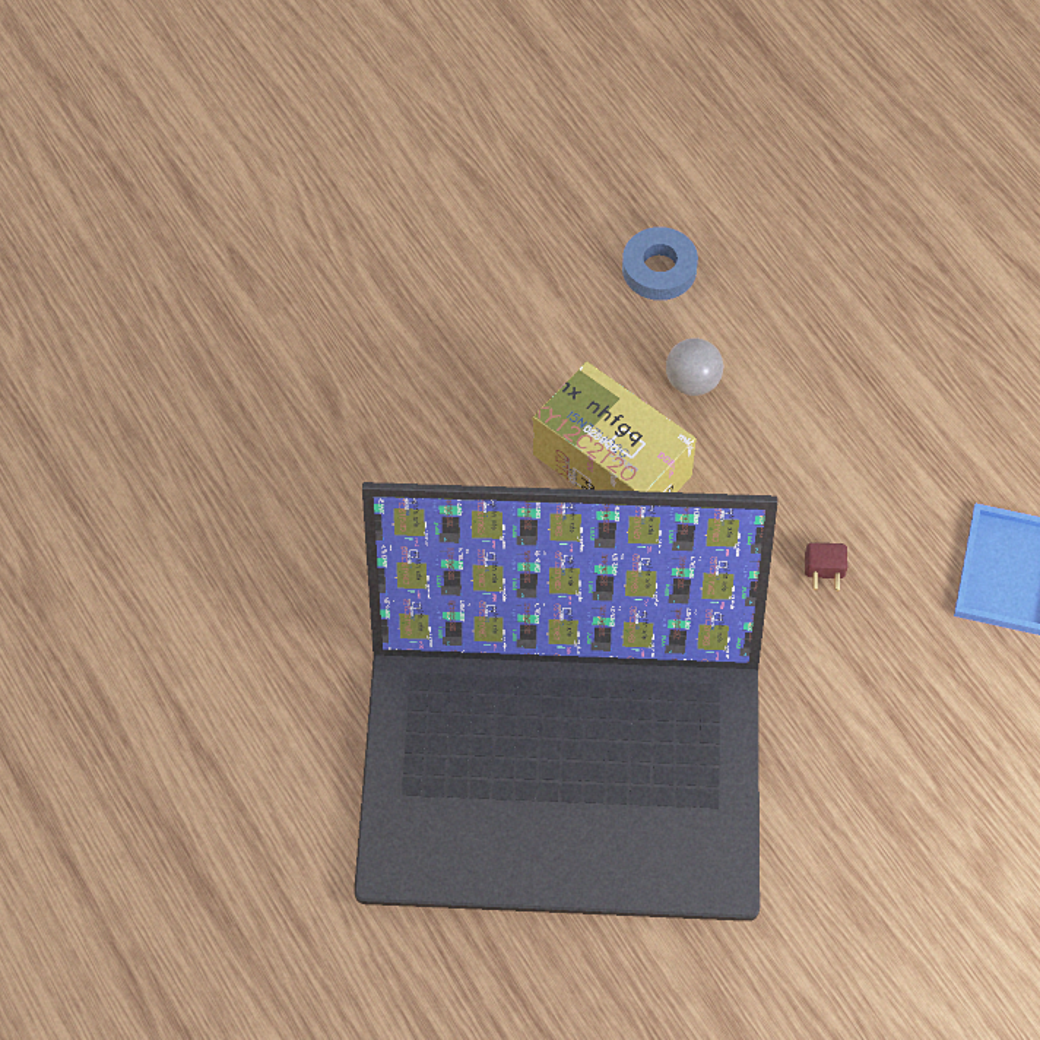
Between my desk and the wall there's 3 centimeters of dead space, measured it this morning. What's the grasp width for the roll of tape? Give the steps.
Depth ≈ 209.8 cm
Edge pixels: (622, 263), (697, 263)
Size in the image = 697 - 622 = 75 px
Focal length ≈ 2240 px
Actual size = depth × size in the image / focal length = 209.8 × 75 / 2240 = 7.0 cm
